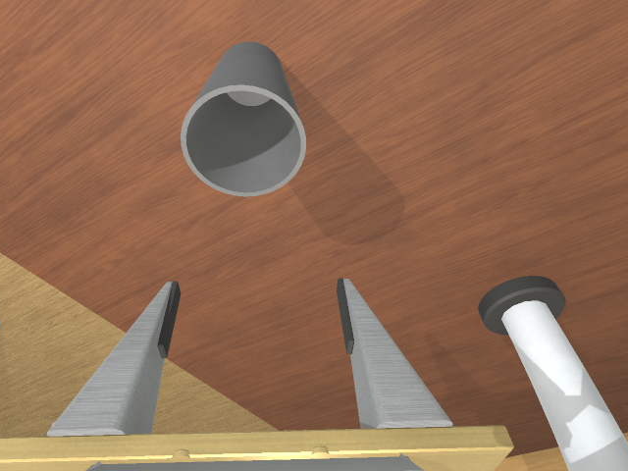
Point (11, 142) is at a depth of 31.5 cm.
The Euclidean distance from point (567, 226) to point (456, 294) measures 13.3 cm.
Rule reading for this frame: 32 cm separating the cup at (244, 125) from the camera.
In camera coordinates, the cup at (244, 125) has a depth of 32 cm.
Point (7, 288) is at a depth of 163.2 cm.
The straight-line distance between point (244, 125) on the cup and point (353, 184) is 13.5 cm.
